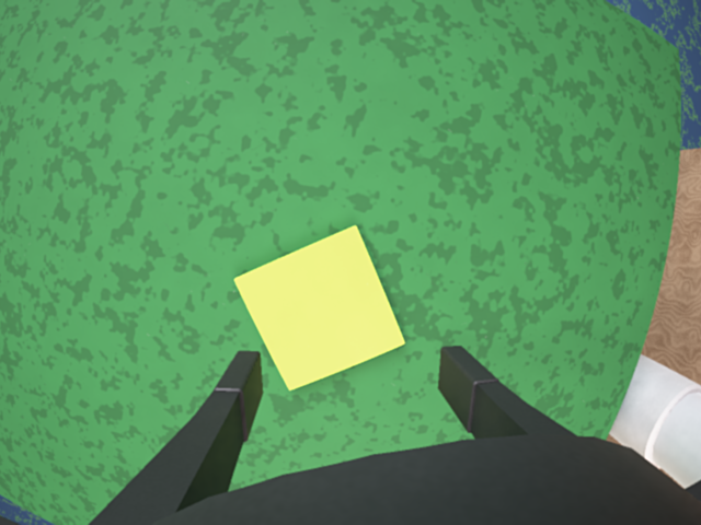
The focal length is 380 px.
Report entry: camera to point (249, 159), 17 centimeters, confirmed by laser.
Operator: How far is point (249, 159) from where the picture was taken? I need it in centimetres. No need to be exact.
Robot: Depth: 17 centimeters.
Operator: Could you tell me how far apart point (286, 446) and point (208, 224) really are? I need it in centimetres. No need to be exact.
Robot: It comes to 13 centimeters.
